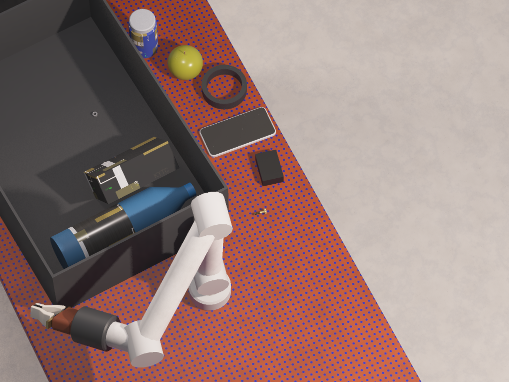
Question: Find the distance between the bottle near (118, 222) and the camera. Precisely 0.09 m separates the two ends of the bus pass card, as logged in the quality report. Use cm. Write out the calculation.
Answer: True size ≈ 31.9 cm
Edges: (55, 254), (191, 184)
Size in pixels = √((191 - 55)² + (254 - 184)²) = 153 px
Focal length ≈ 2380 px
Depth = focal length × true size / size in pixels = 2380 × 31.9 / 153 = 496.2 cm
